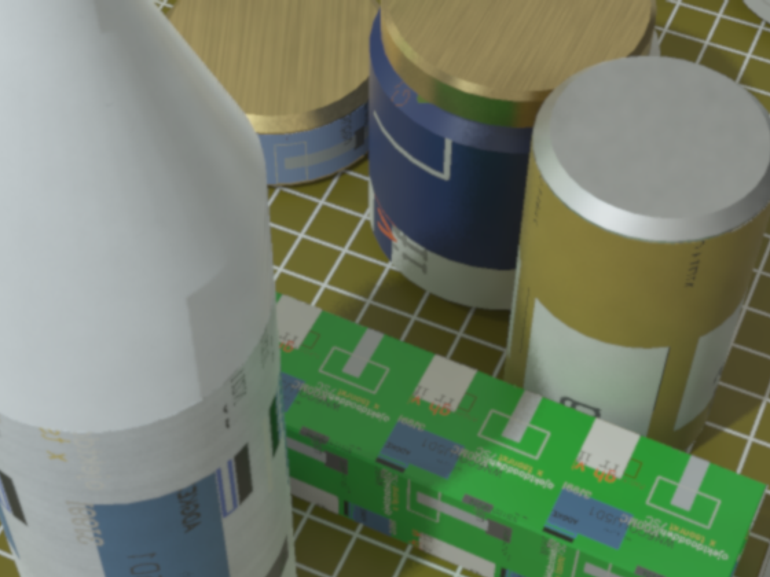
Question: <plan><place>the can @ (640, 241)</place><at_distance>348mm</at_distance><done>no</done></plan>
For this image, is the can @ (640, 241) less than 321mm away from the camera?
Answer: no

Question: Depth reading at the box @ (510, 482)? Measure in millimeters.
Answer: approx. 463mm

